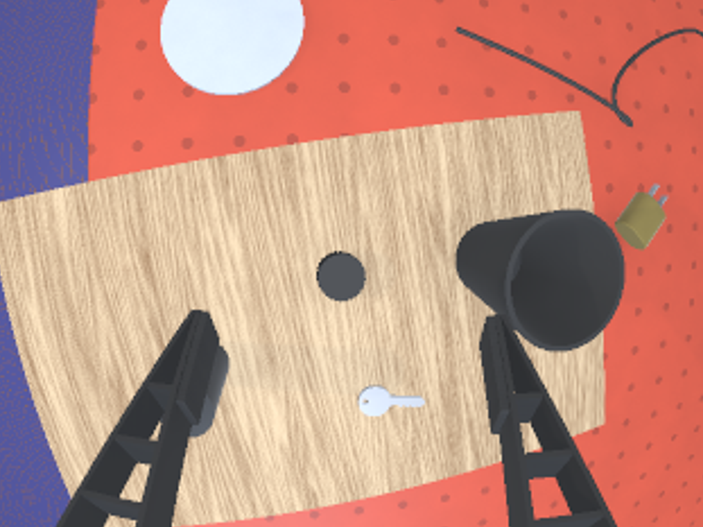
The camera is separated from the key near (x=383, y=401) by 324 mm.
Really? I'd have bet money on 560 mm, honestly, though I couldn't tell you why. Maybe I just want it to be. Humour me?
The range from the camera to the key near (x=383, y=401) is 324 mm.
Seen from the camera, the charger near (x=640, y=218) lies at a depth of 314 mm.
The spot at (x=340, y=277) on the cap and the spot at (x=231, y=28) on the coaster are 171 mm apart.
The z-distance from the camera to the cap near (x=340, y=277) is 297 mm.
